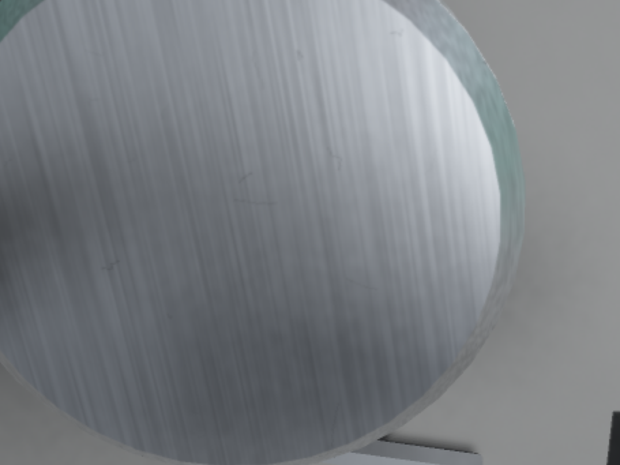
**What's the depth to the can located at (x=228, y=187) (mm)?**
Approximately 125 millimeters.

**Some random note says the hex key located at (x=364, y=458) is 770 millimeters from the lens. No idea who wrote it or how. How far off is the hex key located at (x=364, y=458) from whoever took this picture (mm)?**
Approximately 176 millimeters.

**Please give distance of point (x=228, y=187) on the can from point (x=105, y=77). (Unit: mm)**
Approximately 22 millimeters.

